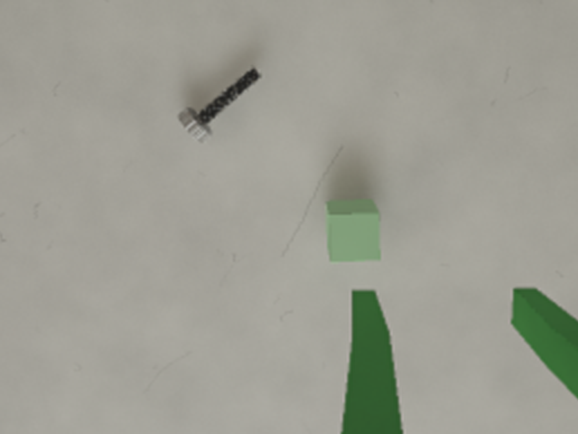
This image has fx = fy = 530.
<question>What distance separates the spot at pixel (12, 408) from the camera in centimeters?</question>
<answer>Approx. 24.7 cm.</answer>
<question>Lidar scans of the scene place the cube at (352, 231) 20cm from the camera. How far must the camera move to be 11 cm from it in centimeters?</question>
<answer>9 cm.</answer>
